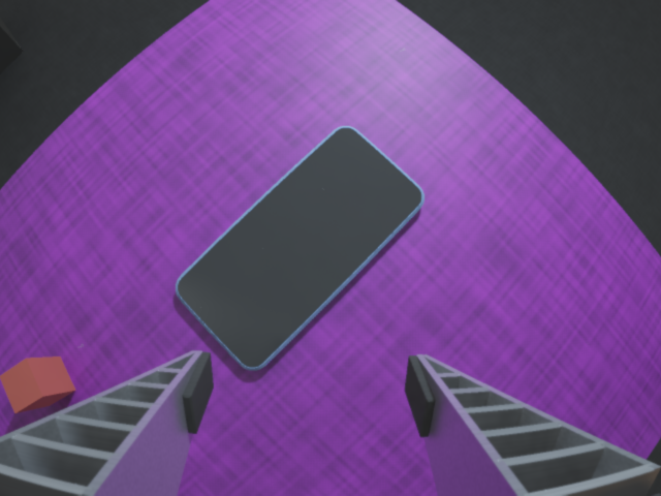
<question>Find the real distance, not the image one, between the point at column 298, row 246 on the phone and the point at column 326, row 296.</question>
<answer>About 3.4 centimeters.</answer>
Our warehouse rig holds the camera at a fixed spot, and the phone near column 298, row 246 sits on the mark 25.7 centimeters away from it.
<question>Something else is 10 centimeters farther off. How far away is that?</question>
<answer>35.7 centimeters.</answer>
